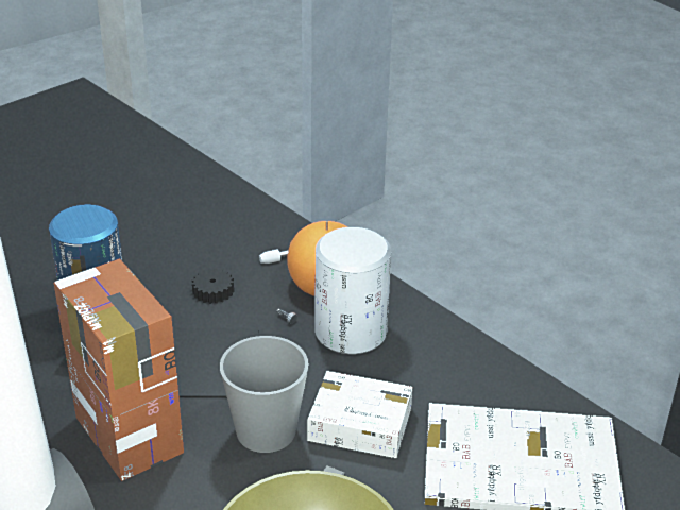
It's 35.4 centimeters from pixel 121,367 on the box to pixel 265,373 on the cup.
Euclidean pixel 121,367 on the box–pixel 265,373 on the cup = 35.4 centimeters
